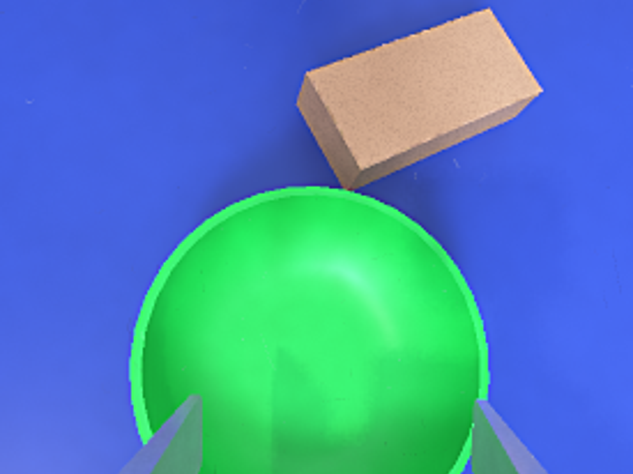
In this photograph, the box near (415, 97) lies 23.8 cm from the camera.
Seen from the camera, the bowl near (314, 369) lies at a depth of 22.2 cm.
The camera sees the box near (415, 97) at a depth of 23.8 cm.
